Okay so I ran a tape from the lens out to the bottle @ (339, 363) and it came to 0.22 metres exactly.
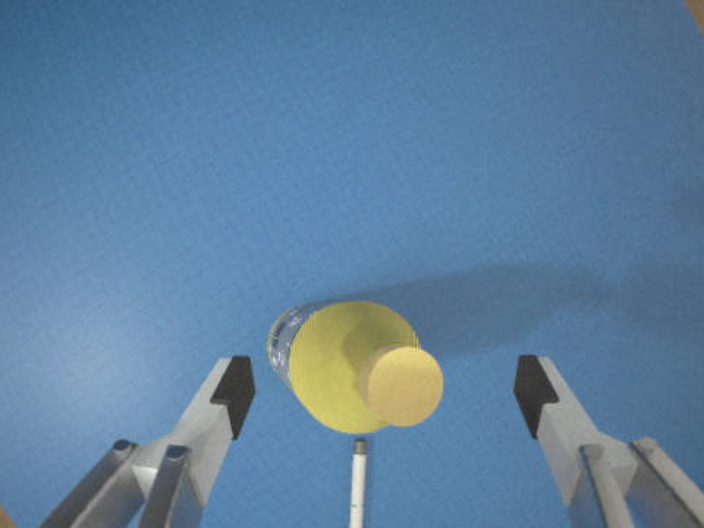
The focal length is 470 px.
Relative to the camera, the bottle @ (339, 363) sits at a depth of 0.22 metres.
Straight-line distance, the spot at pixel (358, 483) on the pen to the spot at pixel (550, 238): 0.321 metres.
